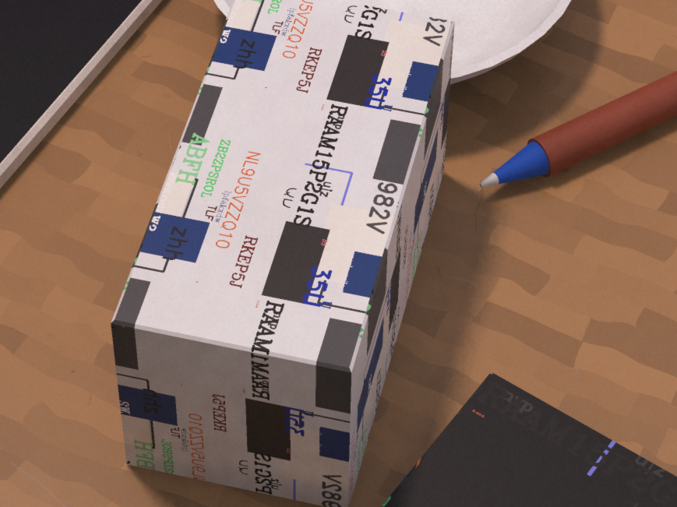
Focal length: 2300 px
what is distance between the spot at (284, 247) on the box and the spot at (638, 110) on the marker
15.6 cm
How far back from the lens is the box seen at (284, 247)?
60.6 cm
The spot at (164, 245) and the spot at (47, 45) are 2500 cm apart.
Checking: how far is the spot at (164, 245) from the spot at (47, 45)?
I think there's been a mix-up: it looks like 14.8 cm, not 2500 cm.
